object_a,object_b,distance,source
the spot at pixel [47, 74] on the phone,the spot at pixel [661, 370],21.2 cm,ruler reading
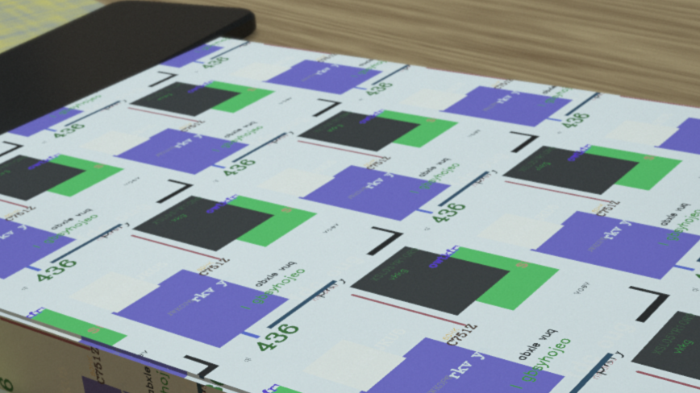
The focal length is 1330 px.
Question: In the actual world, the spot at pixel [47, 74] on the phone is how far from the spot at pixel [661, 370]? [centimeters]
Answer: 21.2 cm

